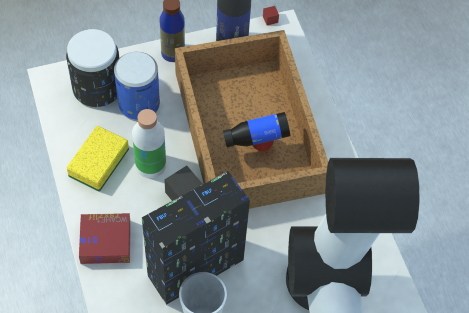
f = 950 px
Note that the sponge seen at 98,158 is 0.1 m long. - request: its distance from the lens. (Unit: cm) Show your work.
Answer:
True size: about 10.0 cm (given)
Edges: (80, 182), (114, 133)
Size in pixels = sqrt((114 - 80)^2 + (182 - 133)^2) = 60 px
Distance = focal length * true size / size in pixels = 950 * 10.0 / 60 = 158.3 cm
